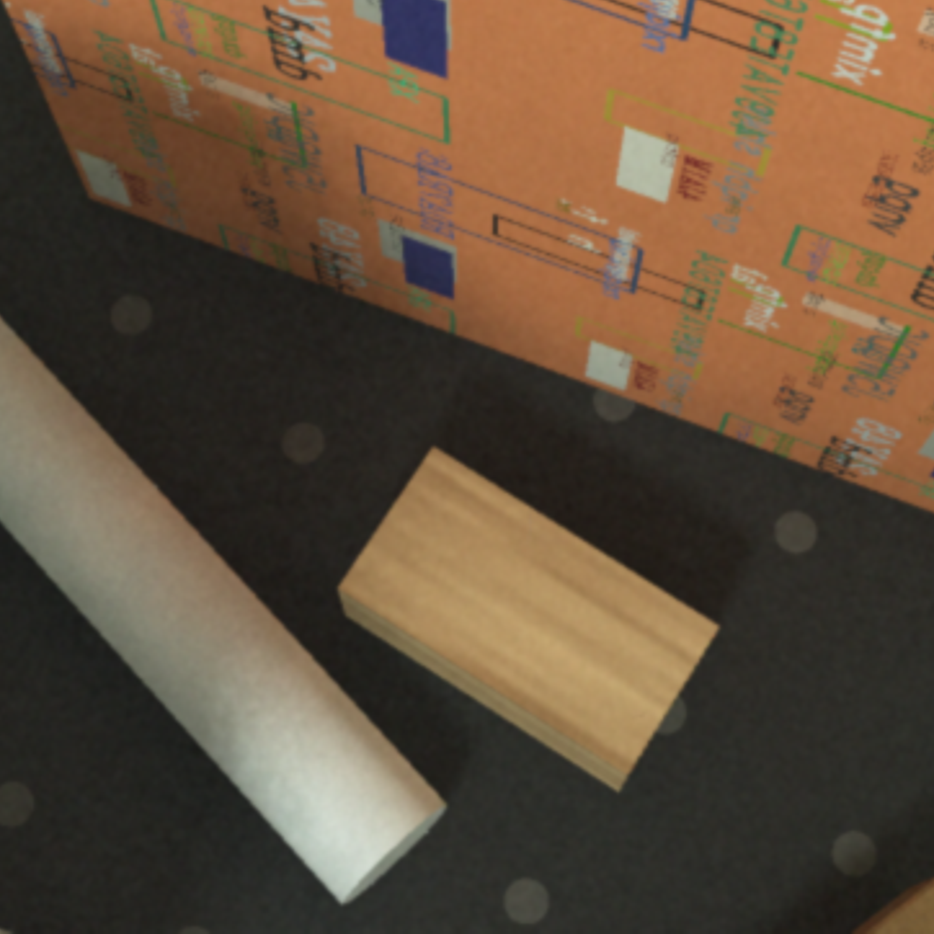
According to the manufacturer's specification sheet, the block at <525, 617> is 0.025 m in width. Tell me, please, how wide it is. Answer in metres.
0.025

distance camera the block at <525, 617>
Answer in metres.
0.312

